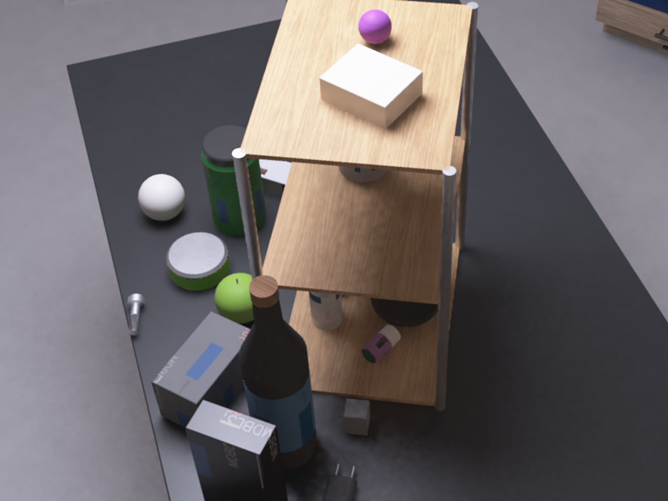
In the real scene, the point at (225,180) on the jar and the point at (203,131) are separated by 10.5 inches, point to point.
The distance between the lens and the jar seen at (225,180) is 60.7 inches.
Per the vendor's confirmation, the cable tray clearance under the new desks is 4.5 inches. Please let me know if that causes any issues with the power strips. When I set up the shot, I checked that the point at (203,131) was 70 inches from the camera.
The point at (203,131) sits 70 inches from the camera.
